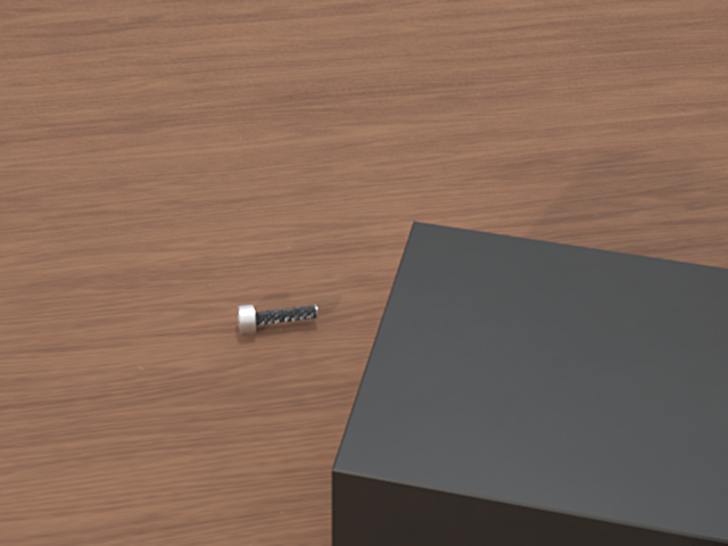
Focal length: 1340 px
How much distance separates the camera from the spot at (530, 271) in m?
0.586 m

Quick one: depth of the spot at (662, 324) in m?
0.56 m

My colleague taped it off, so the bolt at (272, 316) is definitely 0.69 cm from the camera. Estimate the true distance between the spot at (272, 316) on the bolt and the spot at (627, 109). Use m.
0.307 m

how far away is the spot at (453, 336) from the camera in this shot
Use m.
0.553 m

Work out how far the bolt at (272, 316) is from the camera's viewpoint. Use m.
I think there's been a mix-up: it looks like 0.688 m, not 0.69 cm.

